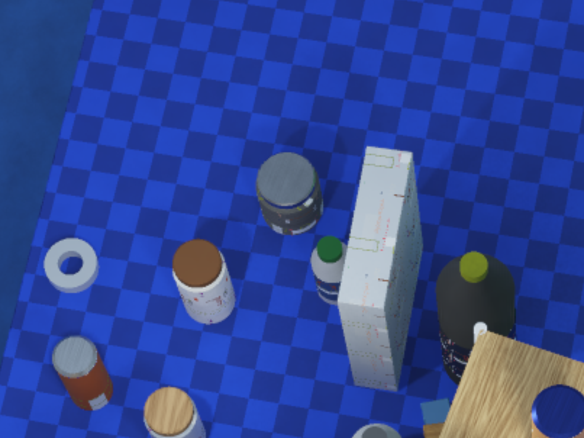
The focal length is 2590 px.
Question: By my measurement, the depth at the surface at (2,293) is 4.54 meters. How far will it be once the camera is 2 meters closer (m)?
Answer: 2.54 meters

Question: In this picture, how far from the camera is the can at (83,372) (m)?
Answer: 3.34 meters

